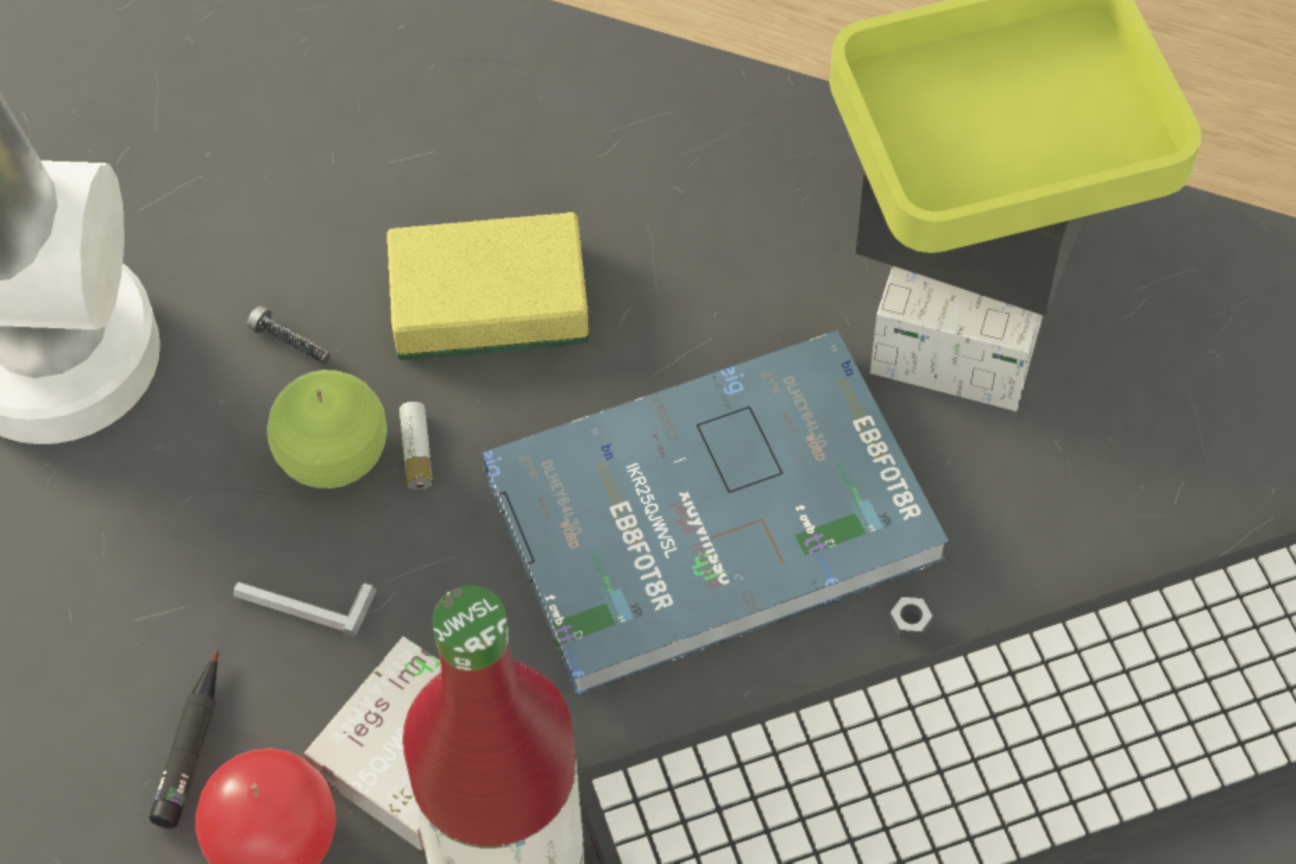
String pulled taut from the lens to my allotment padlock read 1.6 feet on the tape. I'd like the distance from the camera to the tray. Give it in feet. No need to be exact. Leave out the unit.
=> 4
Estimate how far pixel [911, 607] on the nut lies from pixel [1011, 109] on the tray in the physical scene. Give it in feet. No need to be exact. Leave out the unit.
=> 1
